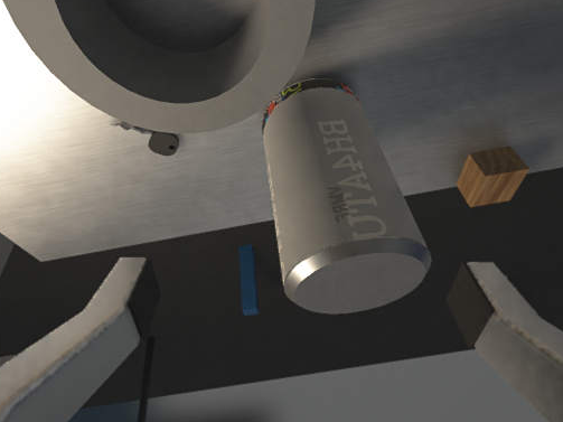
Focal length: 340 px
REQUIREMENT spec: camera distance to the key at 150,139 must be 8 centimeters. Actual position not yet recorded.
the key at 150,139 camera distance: 22 centimeters
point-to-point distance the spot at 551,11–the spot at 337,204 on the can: 17 centimeters
